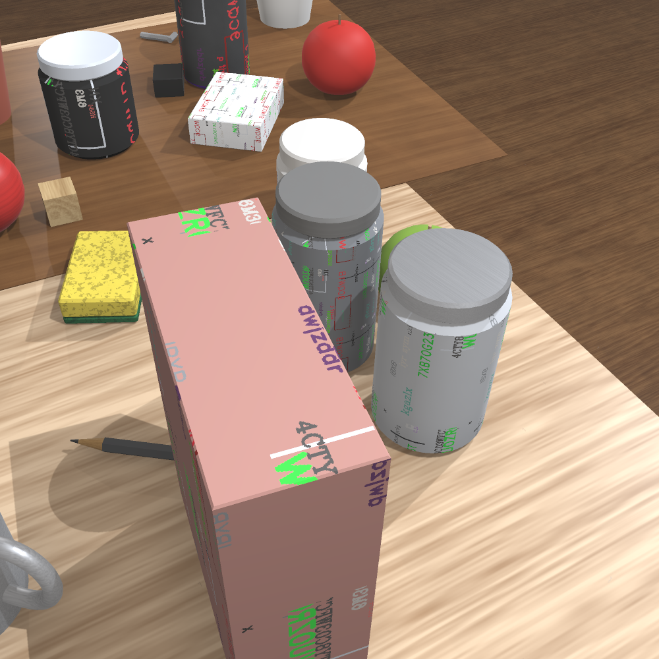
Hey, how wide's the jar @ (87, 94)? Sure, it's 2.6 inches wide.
Based on your figure, 2.6 inches.

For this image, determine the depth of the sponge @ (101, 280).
It's 19.8 inches away.

